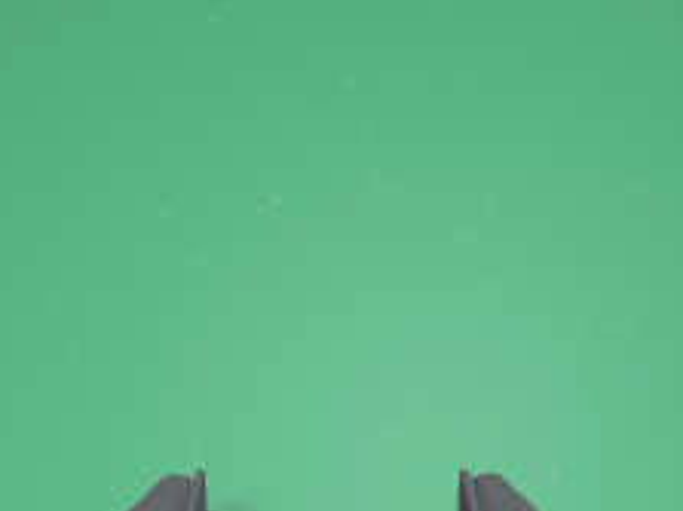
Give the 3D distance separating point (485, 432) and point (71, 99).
It's about 232 millimetres.

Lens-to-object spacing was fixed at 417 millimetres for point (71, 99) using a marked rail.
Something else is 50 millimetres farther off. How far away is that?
Going by the figure you gave, it's 467 millimetres.

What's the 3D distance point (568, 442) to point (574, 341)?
I get 40 millimetres.

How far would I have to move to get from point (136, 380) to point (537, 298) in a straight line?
I get 158 millimetres.

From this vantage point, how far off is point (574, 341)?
The depth is 361 millimetres.

